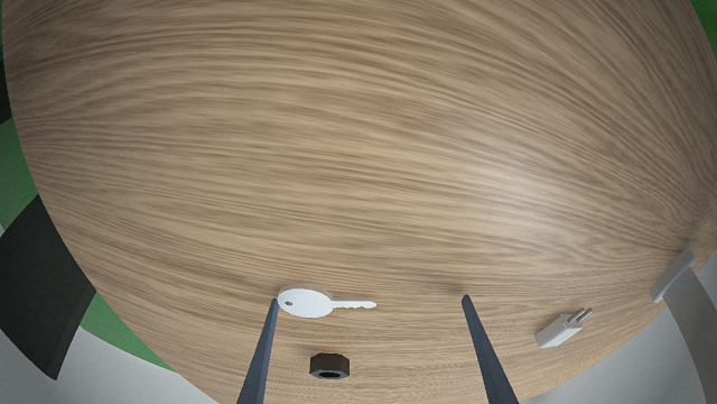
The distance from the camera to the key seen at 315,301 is 4.6 in.
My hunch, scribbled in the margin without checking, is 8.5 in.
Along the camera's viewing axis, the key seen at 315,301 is 4.6 in out.
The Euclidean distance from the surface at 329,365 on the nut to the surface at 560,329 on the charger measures 7.2 in.
